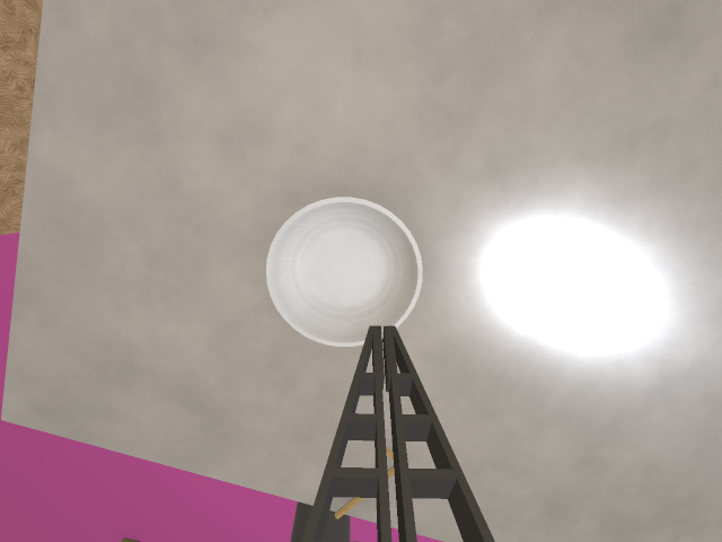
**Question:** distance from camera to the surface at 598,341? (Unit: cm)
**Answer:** 24.3cm

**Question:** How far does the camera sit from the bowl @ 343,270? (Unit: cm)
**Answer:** 21.9cm

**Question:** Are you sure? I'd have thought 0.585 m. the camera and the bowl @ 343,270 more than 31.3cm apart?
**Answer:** no

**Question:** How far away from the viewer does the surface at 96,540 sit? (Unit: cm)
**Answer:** 118.4cm

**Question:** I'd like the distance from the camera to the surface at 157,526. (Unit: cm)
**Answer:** 117.1cm

